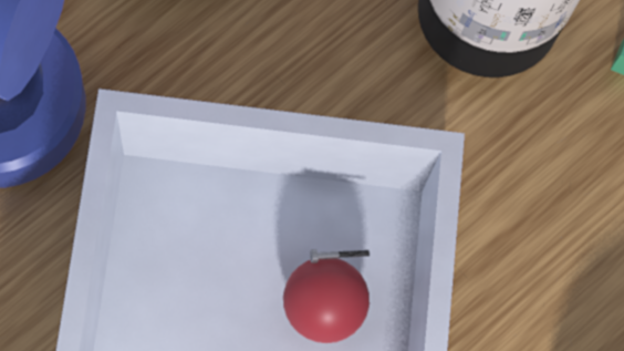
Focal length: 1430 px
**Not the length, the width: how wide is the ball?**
About 4.6 cm.

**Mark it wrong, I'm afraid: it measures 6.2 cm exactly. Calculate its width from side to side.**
That's given as 6.2 cm.

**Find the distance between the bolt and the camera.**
It's 104.9 cm away.

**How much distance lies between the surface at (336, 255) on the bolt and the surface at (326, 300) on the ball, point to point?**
It comes to 3.7 cm.

